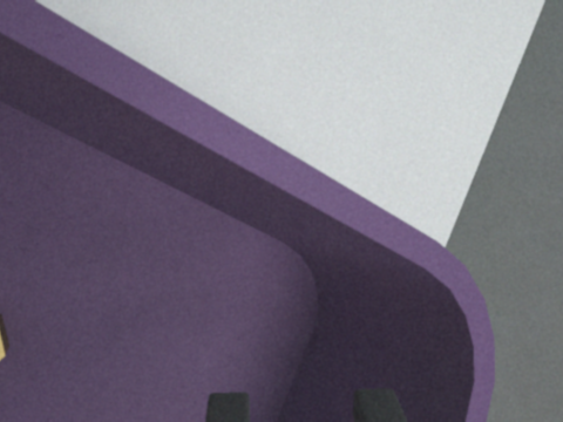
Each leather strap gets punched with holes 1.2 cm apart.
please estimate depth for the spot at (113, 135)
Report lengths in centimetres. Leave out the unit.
11.3
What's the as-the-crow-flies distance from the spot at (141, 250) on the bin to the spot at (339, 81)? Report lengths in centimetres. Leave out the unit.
11.5
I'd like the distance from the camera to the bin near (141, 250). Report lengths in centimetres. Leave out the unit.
15.8
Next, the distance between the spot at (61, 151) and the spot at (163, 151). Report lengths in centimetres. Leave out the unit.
6.2
